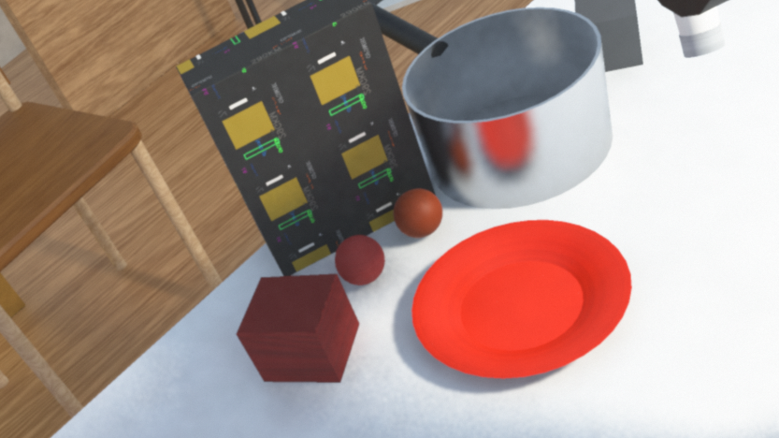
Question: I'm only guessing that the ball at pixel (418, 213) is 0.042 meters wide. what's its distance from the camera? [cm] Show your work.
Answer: Real size ≈ 4.0 cm
Opposite edges: (394, 213), (441, 213)
Size in pixels = 441 − 394 = 47 px
Focal length ≈ 910 px
Depth = focal length × real size ÷ size in pixels = 910 × 4.0 ÷ 47 = 77.4 cm
